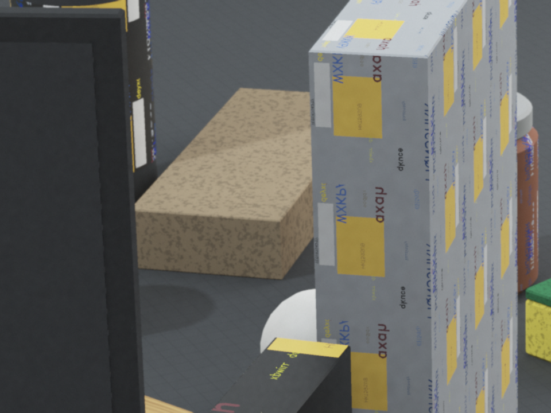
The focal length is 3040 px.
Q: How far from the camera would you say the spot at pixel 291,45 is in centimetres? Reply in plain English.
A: About 230.6cm.
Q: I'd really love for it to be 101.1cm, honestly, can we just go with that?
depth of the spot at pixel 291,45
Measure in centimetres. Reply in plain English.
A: That's 230.6cm.
